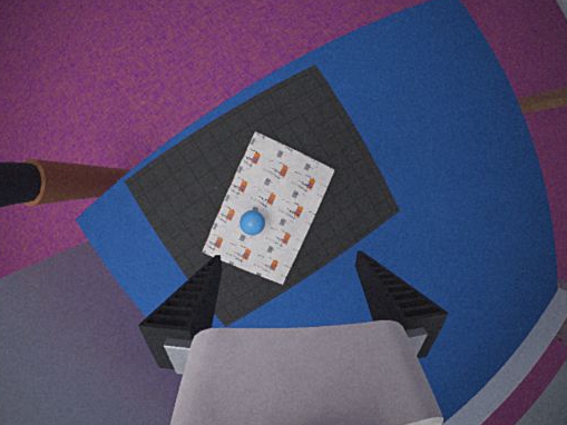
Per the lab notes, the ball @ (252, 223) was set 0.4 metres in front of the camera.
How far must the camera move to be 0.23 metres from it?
0.17 metres
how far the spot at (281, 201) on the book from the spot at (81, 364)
roughly 0.535 metres
